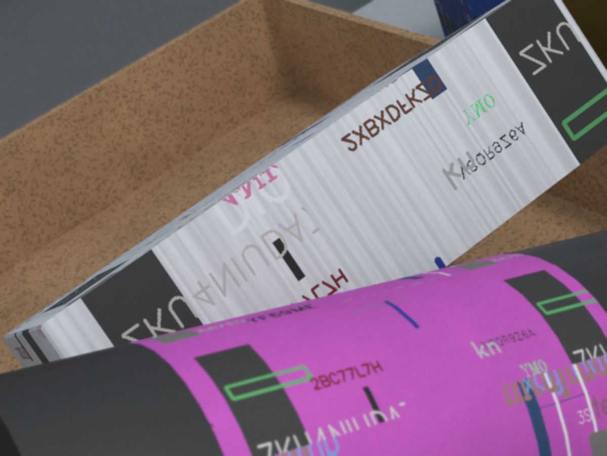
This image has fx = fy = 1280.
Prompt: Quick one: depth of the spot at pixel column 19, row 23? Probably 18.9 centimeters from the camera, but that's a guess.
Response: The camera is 381.6 centimeters from the spot at pixel column 19, row 23.

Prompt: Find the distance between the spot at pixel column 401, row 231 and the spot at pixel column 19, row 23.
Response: Looks like 356.1 centimeters.

